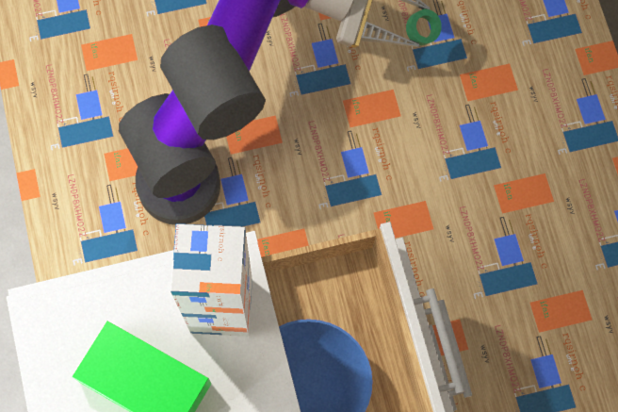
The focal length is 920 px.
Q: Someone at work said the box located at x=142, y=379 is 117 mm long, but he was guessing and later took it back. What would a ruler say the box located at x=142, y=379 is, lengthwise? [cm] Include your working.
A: Distance from the camera: about 102.1 cm
Edge pixels: (90, 349), (195, 410)
Span in pixels = sqrt((195 - 90)^2 + (410 - 349)^2) = 121 px
Physical span = distance from the camera * span in pixels / focal length = 102.1 * 121 / 920 = 13.4 cm
